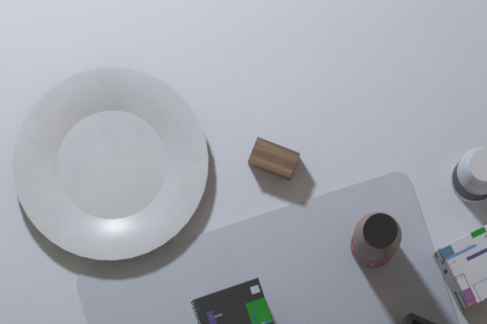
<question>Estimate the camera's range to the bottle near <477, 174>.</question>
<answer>135 centimetres</answer>
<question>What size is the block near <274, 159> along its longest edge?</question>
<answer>5 centimetres</answer>
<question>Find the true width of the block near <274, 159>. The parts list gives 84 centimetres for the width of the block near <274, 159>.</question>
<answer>That 84 centimetres doesn't fit this picture. I'd estimate 3 centimetres.</answer>
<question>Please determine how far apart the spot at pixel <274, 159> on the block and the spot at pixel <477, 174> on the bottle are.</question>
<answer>20 centimetres</answer>
